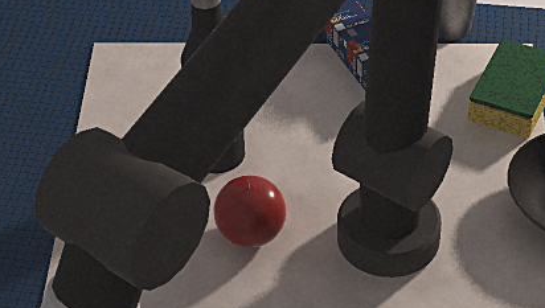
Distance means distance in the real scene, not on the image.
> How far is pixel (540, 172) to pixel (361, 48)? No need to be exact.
25 cm
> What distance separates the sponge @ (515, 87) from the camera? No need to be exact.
147 cm
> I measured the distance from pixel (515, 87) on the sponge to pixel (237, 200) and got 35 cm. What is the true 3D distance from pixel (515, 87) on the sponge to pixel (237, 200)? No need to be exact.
35 cm
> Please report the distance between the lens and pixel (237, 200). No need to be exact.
132 cm
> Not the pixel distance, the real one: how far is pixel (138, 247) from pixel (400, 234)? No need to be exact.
51 cm
